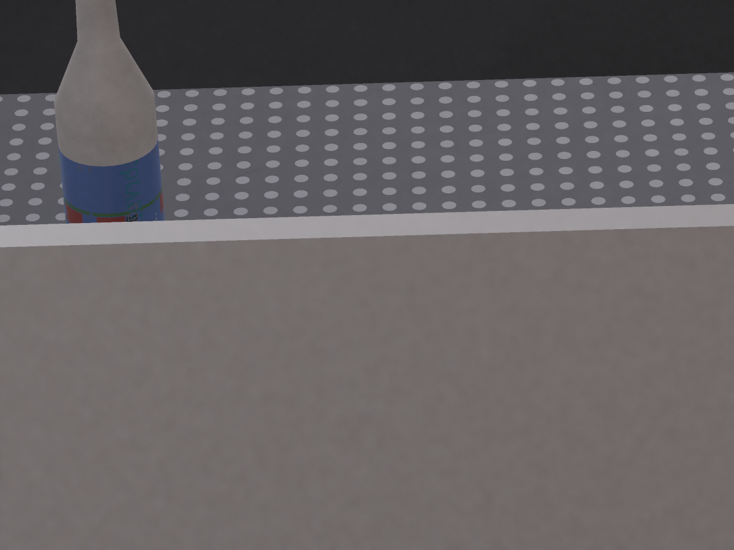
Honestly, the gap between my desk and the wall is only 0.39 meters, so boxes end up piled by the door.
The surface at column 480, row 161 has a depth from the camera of 2.81 meters.
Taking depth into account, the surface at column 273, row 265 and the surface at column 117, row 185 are 0.9 meters apart.
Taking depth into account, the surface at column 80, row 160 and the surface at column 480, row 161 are 0.41 meters apart.
